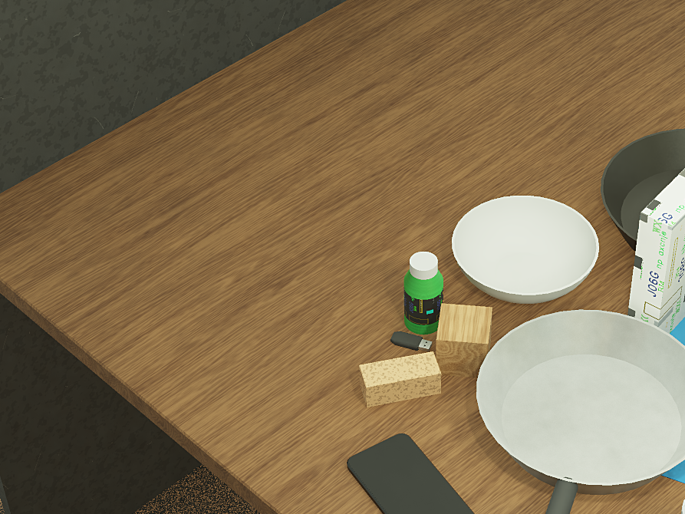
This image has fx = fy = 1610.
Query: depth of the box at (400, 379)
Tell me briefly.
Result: About 1.67 metres from the camera.
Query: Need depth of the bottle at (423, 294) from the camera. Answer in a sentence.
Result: It's about 1.72 metres away.
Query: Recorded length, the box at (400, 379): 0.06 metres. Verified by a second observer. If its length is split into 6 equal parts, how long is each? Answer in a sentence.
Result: That comes to 0.01 metres.
